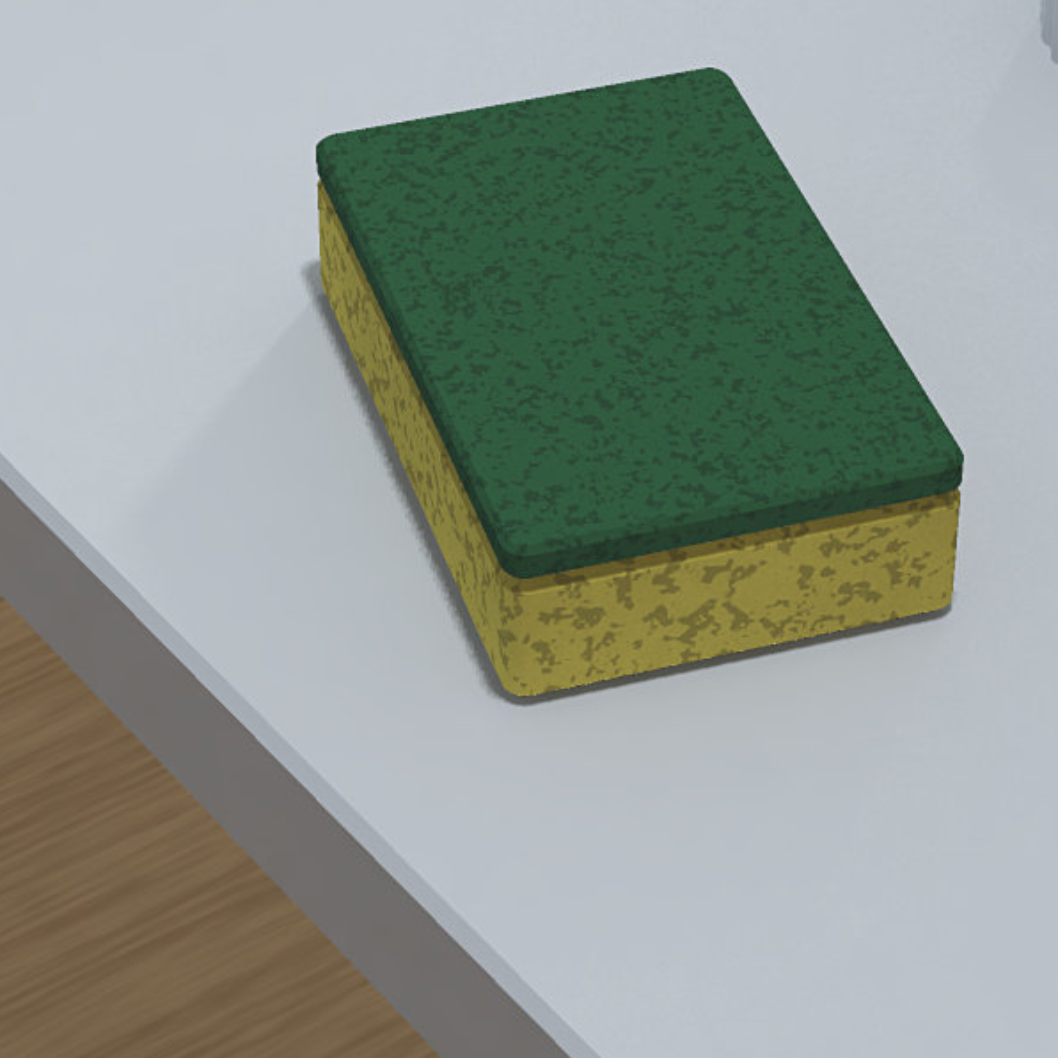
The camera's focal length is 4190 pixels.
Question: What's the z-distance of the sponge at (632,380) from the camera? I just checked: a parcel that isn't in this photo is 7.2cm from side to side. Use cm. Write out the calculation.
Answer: True size ~ 7.6 cm
Edges: (386, 424), (879, 320)
Apparent size = sqrt((879 - 386)**2 + (424 - 320)**2) = 504 px
Distance = focal length * true size / apparent size = 4190 * 7.6 / 504 = 63.2 cm
